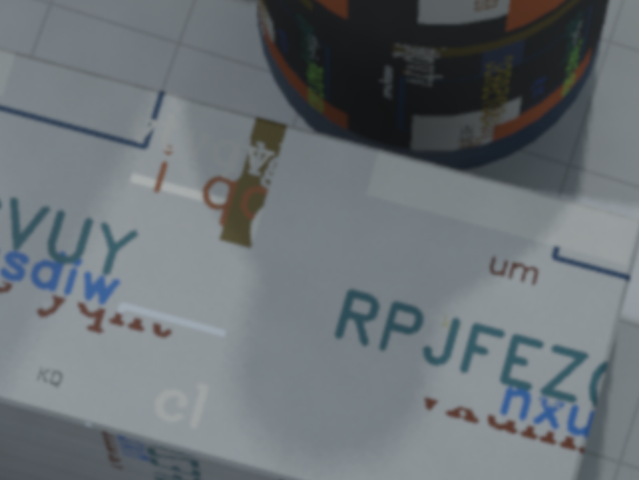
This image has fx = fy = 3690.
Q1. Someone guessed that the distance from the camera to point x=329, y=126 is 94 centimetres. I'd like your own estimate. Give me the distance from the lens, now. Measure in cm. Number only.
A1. 72

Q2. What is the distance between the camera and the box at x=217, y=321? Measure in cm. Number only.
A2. 64.7

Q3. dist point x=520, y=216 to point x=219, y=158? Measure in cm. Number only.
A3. 5.4

